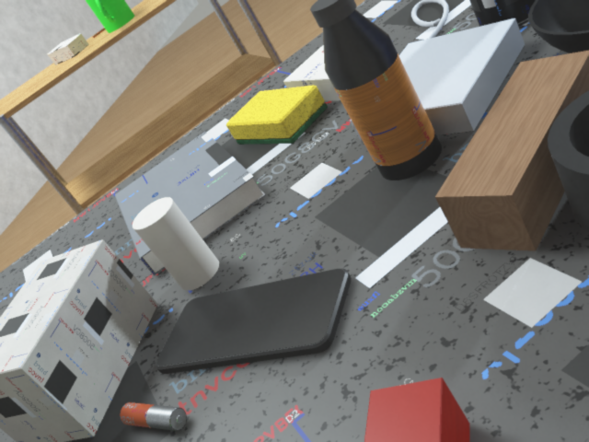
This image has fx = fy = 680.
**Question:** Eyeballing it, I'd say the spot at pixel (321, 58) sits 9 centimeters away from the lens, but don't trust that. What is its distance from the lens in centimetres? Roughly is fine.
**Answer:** About 74 centimeters.

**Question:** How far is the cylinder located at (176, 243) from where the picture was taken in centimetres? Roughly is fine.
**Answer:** About 53 centimeters.

